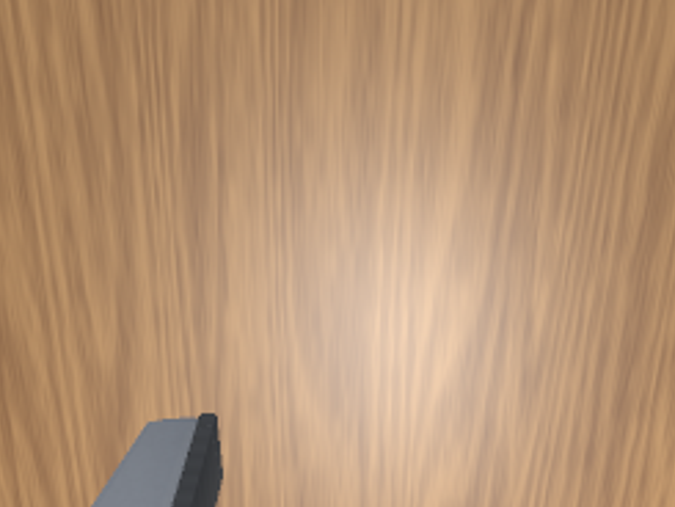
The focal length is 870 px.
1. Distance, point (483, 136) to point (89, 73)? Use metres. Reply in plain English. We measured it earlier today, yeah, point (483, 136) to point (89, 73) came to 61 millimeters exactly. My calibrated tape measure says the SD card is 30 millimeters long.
The vector from point (483, 136) to point (89, 73) has a length of 0.061 metres.
